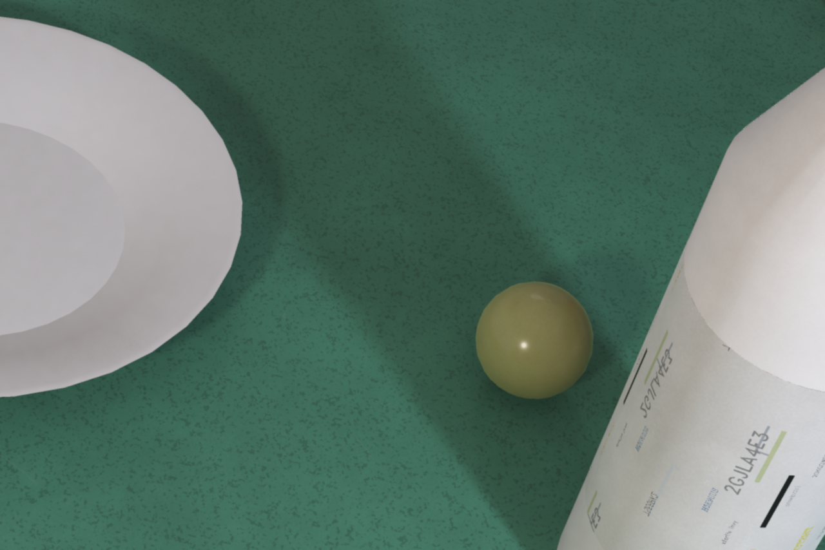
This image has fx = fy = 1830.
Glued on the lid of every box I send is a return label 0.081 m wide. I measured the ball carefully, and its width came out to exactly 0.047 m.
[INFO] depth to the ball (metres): 0.728
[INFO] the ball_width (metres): 0.047
